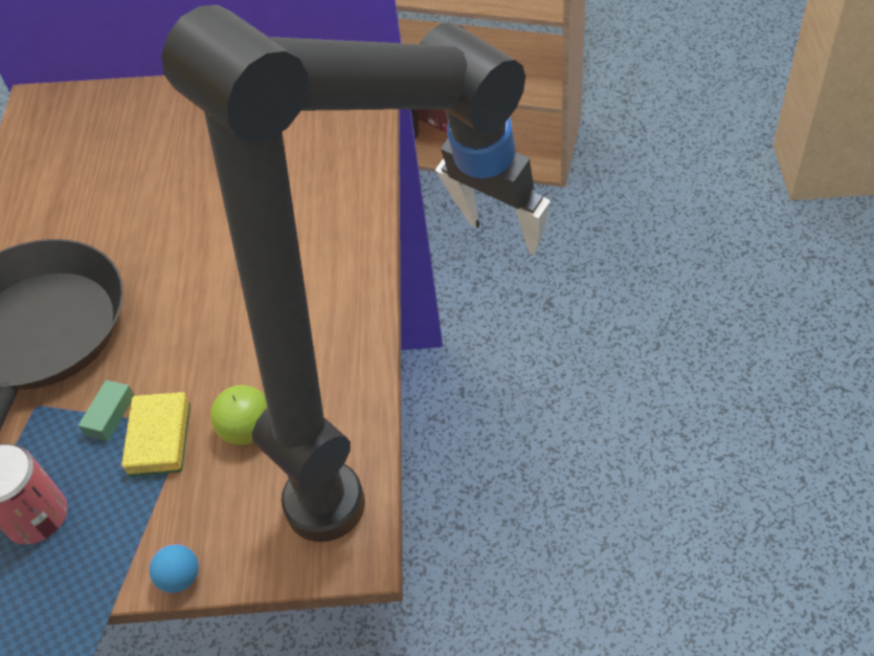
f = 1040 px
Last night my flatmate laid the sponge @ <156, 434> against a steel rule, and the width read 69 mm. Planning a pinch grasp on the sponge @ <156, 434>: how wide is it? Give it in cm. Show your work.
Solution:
Real span = 6.9 cm, as given
There's nothing to calculate: the width is 6.9 cm.
